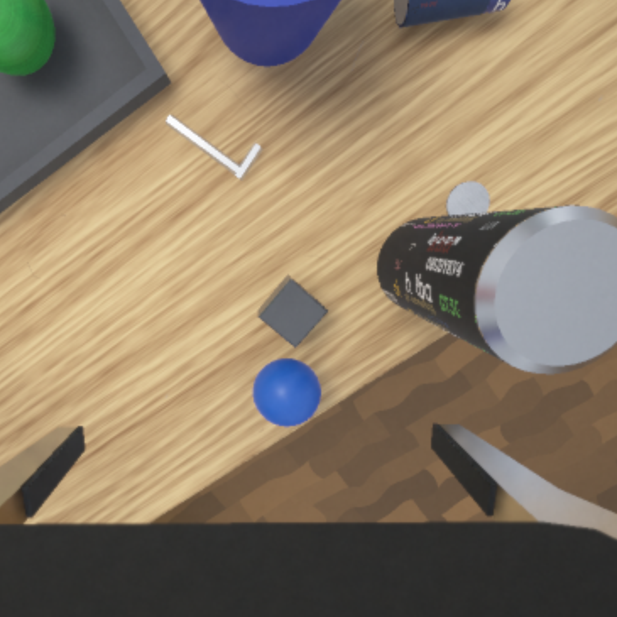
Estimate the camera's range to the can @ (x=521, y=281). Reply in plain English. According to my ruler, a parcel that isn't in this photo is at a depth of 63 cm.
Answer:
The scene depth at the can @ (x=521, y=281) is 15 cm.
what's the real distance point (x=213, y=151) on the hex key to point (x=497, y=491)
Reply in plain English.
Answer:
The distance from point (x=213, y=151) on the hex key to point (x=497, y=491) is 22 cm.
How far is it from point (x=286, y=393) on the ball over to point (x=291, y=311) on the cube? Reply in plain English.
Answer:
Straight-line distance, point (x=286, y=393) on the ball to point (x=291, y=311) on the cube: 4 cm.
